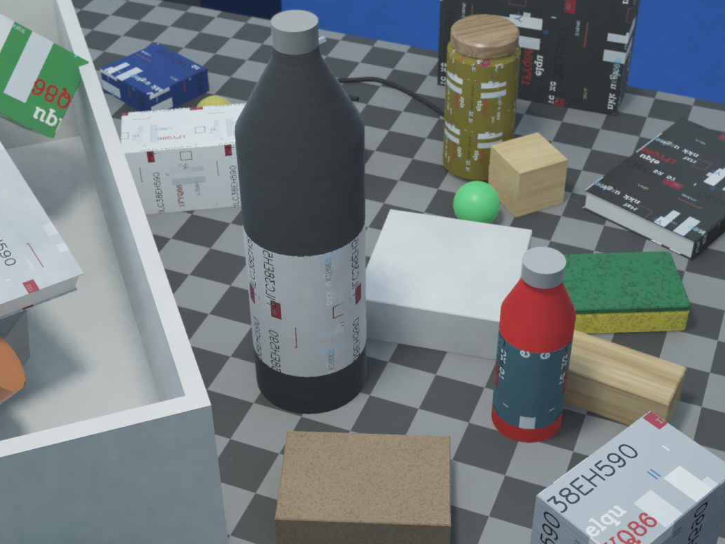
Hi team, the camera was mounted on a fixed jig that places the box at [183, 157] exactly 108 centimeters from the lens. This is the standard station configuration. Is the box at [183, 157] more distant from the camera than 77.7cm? yes
